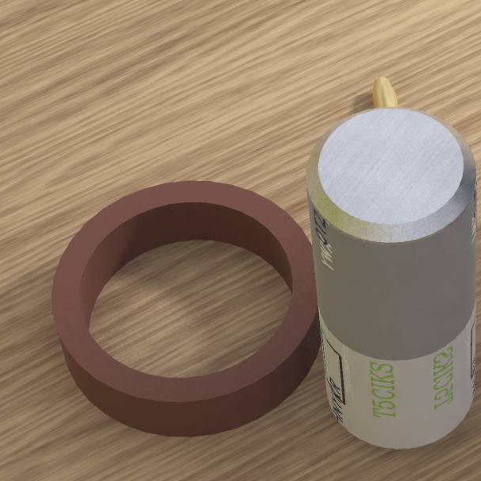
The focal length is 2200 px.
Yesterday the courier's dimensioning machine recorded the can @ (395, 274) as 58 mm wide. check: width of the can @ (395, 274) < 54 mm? no
